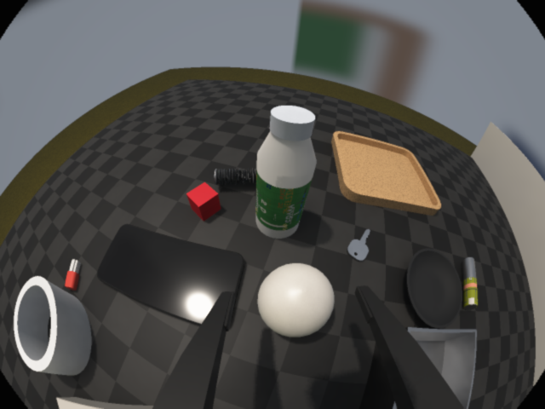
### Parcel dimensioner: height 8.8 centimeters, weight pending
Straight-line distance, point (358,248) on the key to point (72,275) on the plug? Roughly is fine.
32 centimeters

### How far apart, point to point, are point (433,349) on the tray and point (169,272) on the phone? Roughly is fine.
28 centimeters

